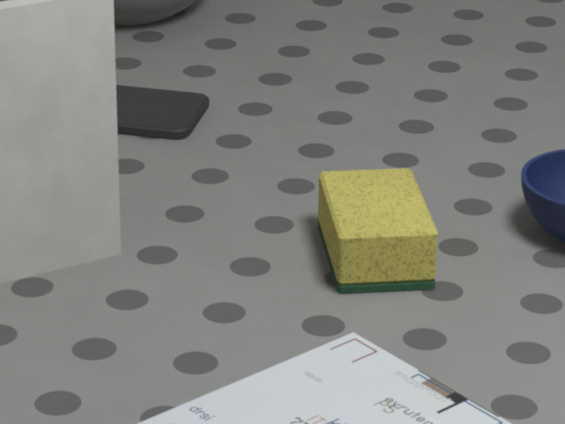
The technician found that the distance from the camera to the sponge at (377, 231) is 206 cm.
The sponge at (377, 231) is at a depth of 206 cm.
